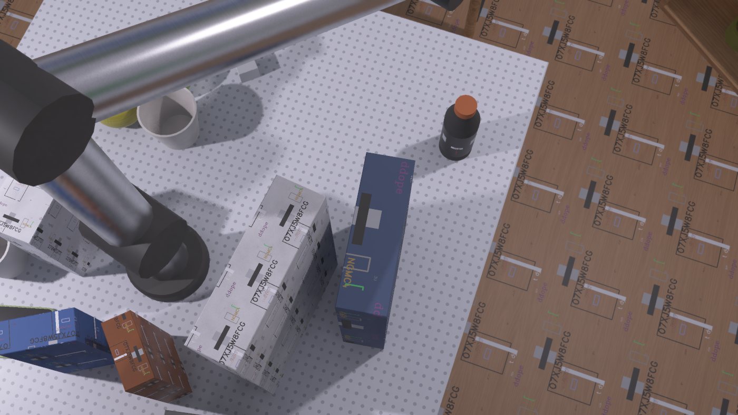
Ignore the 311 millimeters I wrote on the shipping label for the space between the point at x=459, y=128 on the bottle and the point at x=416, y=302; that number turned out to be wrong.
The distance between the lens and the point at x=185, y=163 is 1143 millimeters.
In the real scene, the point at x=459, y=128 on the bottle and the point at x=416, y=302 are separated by 251 millimeters, point to point.
